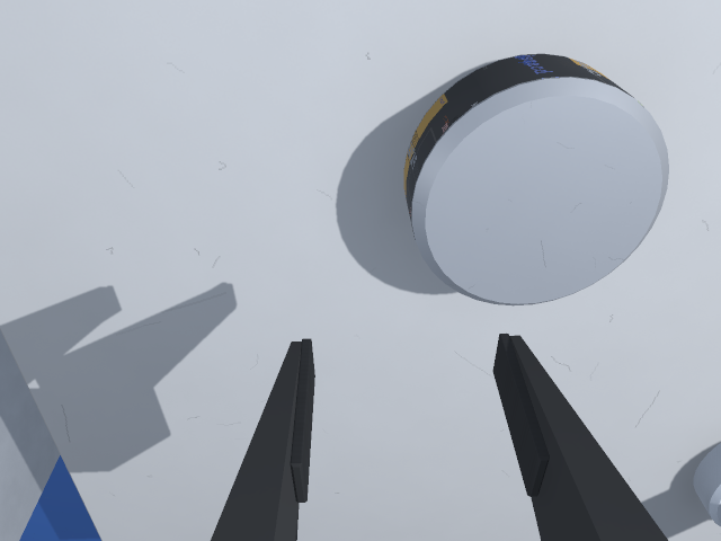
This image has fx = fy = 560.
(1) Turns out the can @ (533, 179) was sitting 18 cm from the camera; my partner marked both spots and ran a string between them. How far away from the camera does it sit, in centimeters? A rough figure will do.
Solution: 18 cm
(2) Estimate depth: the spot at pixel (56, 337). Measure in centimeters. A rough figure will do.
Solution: 26 cm
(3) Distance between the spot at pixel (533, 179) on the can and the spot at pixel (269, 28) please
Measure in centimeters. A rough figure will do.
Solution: 10 cm
